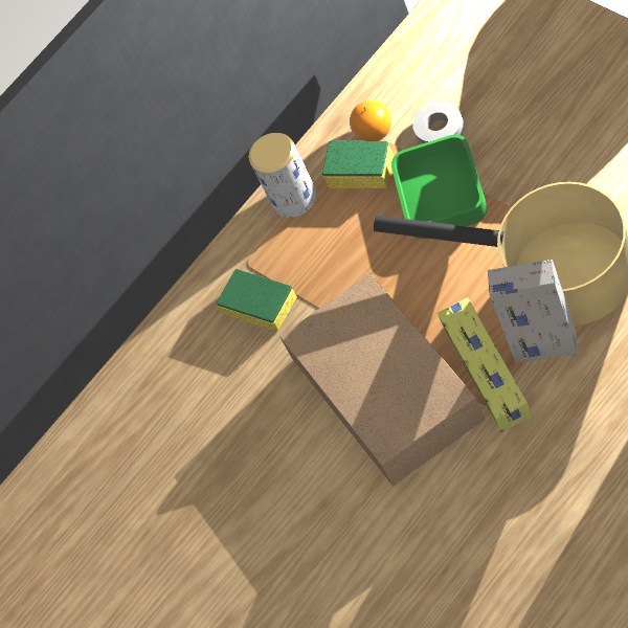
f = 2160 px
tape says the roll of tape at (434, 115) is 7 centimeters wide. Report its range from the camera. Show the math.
True size ≈ 7.0 cm, as given
Edges: (412, 126), (461, 115)
Size in pixels = sqrt((461 - 412)^2 + (126 - 115)^2) = 50 px
Depth = focal length * true size / size in pixels = 2160 * 7.0 / 50 = 302.4 cm
